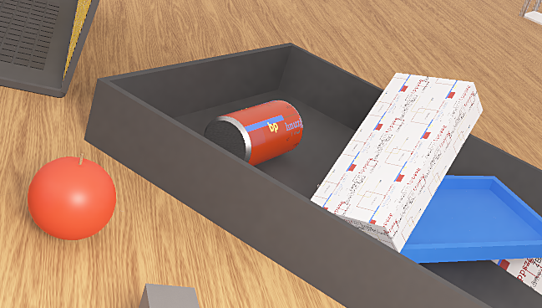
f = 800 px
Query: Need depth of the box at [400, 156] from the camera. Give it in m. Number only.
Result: 0.784
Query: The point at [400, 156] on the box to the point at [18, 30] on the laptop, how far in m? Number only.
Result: 0.576
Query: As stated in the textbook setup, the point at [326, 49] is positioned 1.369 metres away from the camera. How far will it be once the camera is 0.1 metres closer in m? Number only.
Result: 1.269
